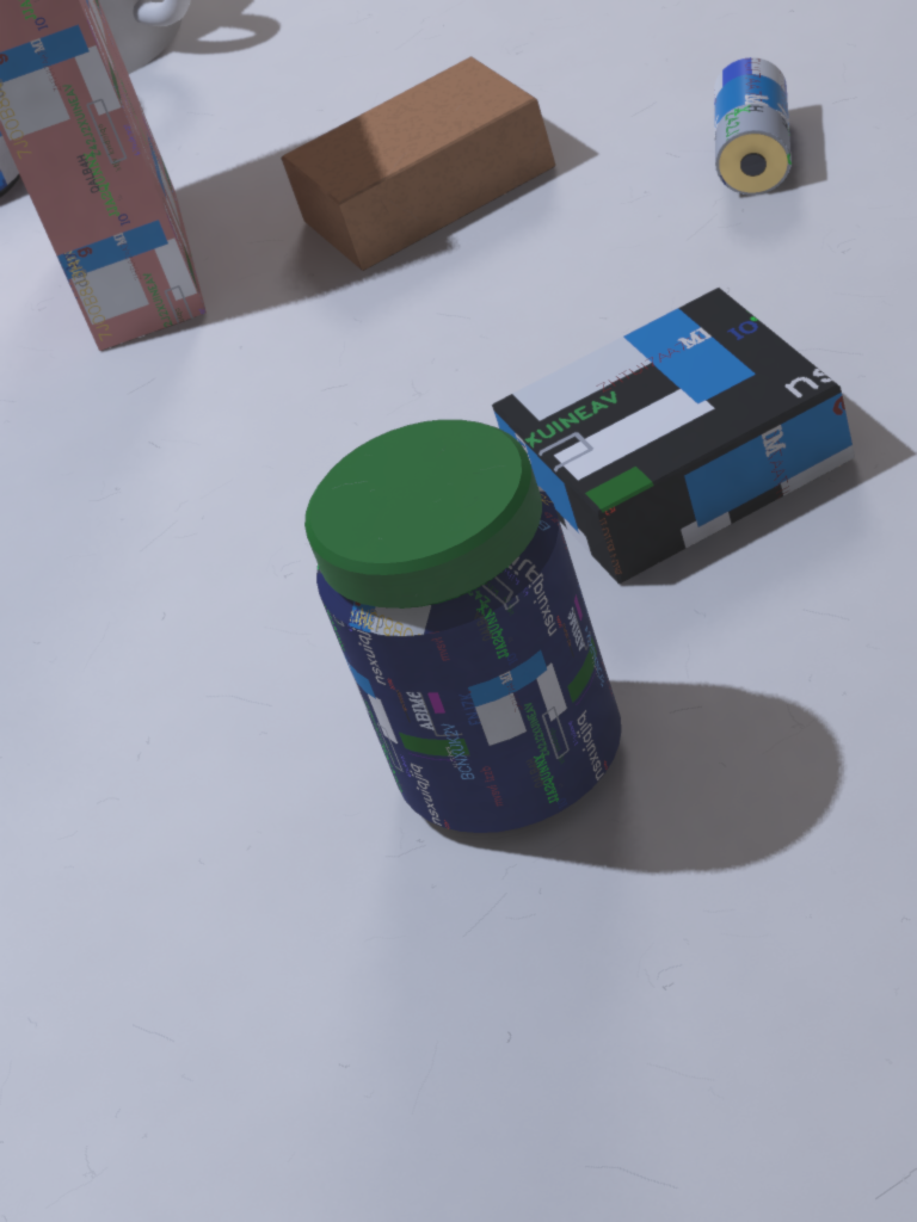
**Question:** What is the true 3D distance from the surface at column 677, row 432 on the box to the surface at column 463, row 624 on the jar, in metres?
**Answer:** 0.143 m

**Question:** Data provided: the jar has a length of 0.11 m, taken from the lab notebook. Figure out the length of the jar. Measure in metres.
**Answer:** 0.11 m

